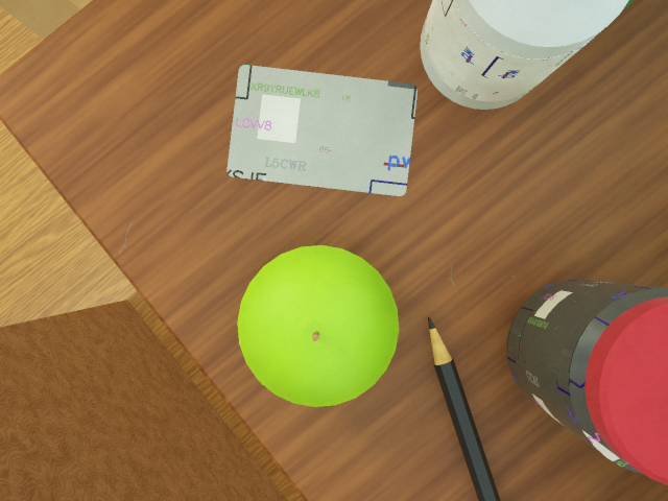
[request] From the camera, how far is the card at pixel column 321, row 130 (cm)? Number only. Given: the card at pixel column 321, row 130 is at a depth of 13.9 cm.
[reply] 13.9
